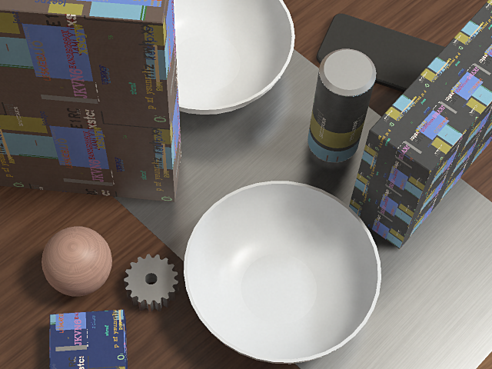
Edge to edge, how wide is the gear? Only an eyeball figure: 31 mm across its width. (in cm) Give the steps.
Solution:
Depth ≈ 96.8 cm
Endpoints: (124, 283), (177, 283)
Span in the image = 177 - 124 = 53 px
Focal length ≈ 1010 px
Physical span = depth * span in the image / focal length = 96.8 * 53 / 1010 = 5.1 cm
